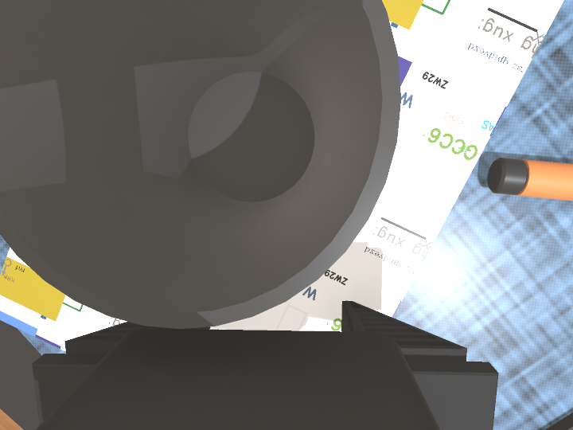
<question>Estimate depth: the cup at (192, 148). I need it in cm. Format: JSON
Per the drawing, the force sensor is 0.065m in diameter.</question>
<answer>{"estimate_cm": 15.2}</answer>
